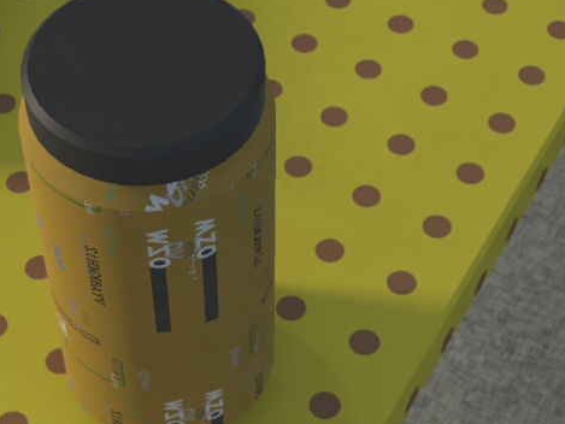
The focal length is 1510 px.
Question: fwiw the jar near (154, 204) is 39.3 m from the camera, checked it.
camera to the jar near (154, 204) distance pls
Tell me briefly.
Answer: That 39.3 m doesn't fit this picture. I'd estimate 39.3 centimeters.

